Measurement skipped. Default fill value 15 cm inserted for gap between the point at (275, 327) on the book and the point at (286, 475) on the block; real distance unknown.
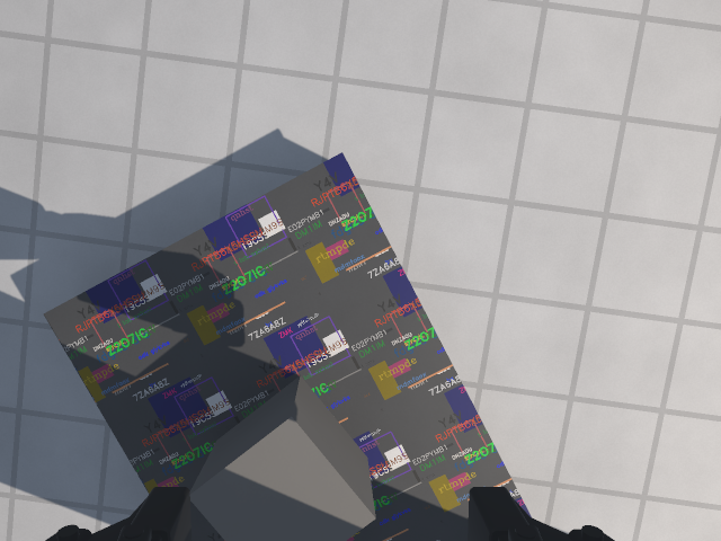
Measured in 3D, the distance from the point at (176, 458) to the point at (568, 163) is 22.7 cm.
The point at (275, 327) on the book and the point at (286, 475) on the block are 6.4 cm apart.
